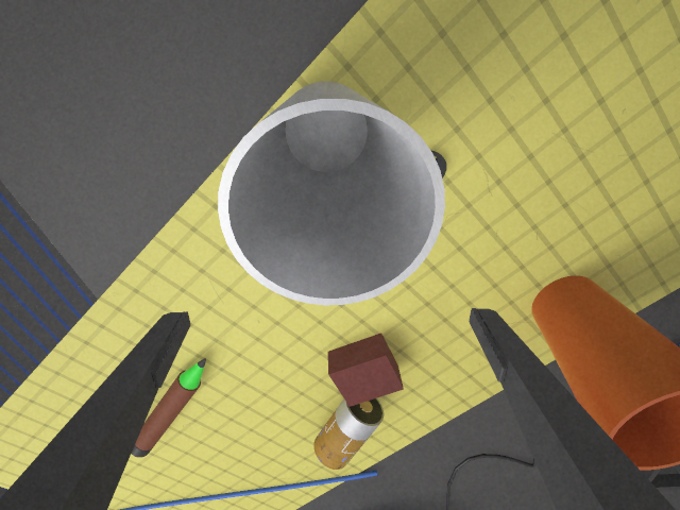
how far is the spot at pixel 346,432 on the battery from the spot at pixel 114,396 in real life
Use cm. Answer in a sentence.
The 3D distance between the spot at pixel 346,432 on the battery and the spot at pixel 114,396 comes to 26 cm.
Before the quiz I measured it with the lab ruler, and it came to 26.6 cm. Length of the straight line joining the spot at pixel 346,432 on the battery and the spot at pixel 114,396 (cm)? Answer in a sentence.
The spot at pixel 346,432 on the battery and the spot at pixel 114,396 are 26.6 cm apart.
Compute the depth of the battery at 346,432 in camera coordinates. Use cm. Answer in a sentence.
Relative to the camera, the battery at 346,432 sits at a depth of 30.5 cm.
